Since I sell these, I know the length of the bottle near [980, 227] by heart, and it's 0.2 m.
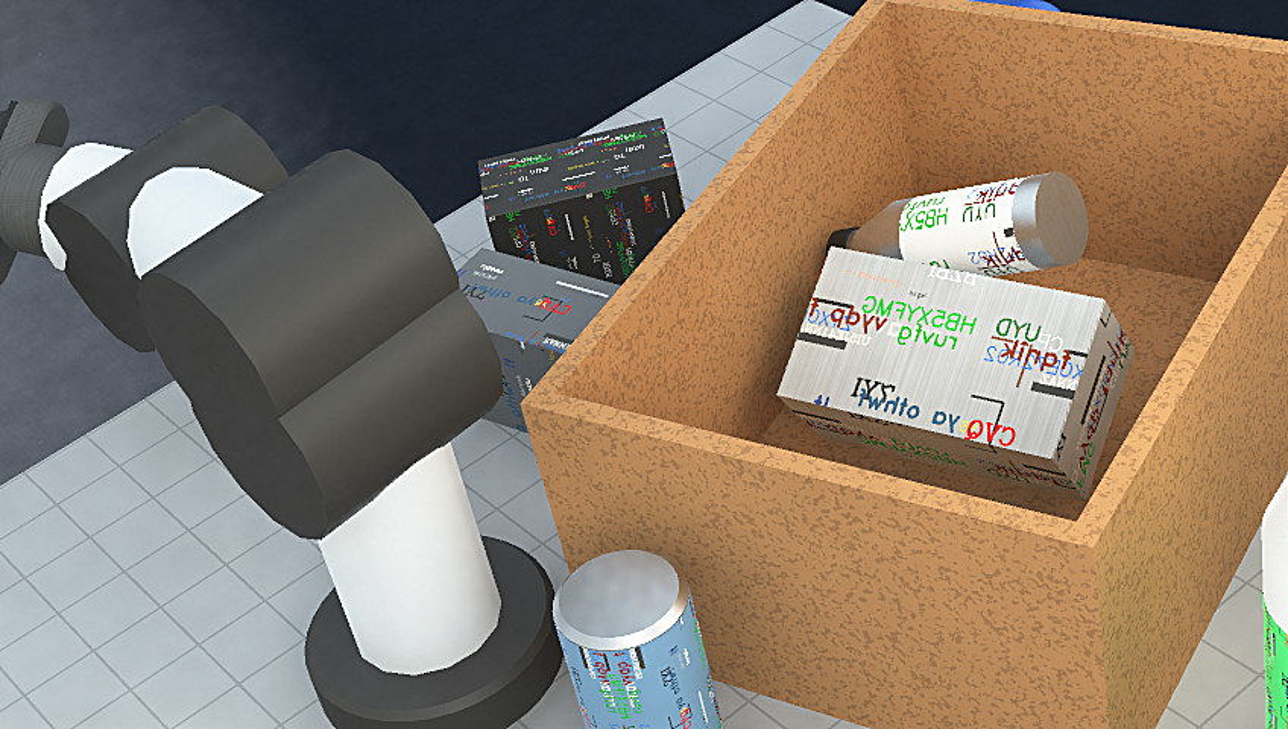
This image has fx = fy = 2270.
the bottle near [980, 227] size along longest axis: 0.2 m
